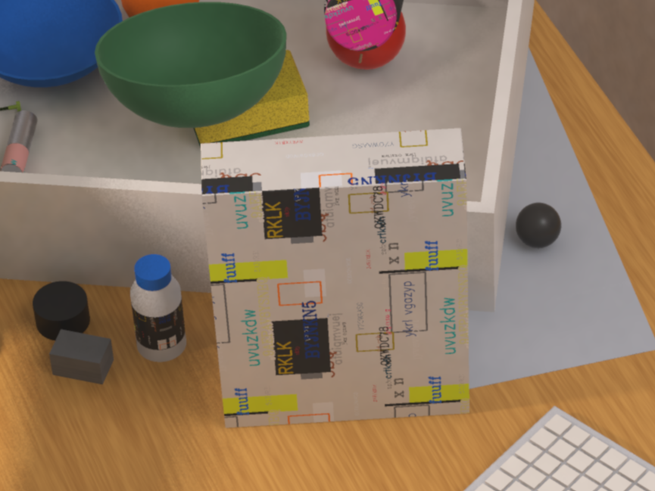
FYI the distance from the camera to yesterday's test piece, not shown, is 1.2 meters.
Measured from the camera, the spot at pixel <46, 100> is 2.76 meters away.
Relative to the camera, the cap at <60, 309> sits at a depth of 2.55 meters.
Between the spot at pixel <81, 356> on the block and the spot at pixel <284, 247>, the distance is 0.26 meters.
